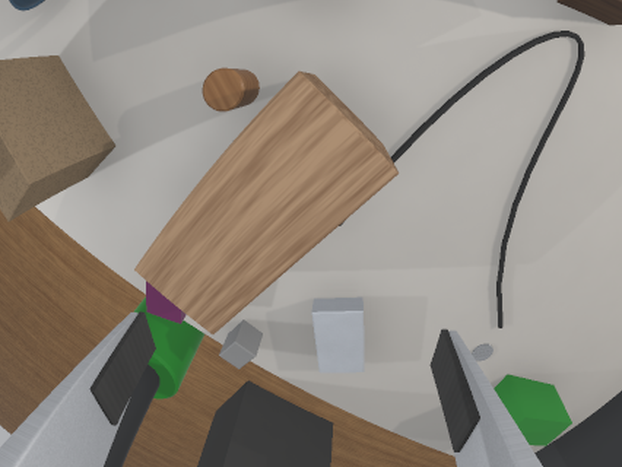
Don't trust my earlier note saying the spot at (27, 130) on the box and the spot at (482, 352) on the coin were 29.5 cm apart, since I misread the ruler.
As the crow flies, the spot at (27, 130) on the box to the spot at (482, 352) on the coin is 40.2 cm.
